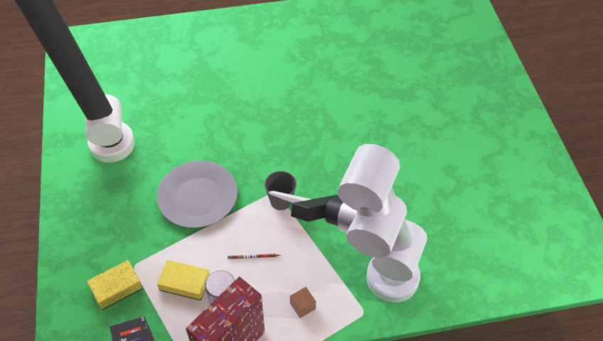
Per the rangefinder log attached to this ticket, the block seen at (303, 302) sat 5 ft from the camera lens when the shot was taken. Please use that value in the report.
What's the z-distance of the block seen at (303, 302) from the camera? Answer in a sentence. The distance between the lens and the block seen at (303, 302) is 5 ft.
